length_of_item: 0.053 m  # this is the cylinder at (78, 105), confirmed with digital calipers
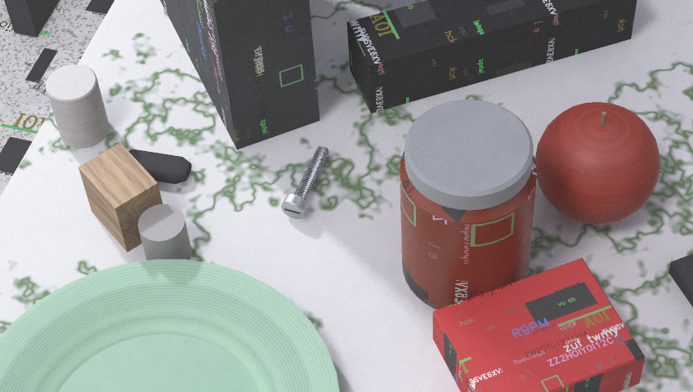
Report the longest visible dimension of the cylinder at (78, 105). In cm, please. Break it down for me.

Real size = 5.3 cm (your figure)
Answer: 5.3 cm
